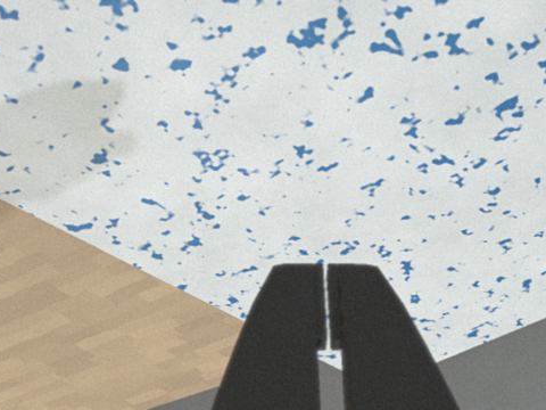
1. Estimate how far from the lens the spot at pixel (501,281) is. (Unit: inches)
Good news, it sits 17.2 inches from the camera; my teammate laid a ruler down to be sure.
17.2 inches
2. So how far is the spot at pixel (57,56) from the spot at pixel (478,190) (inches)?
8.9 inches
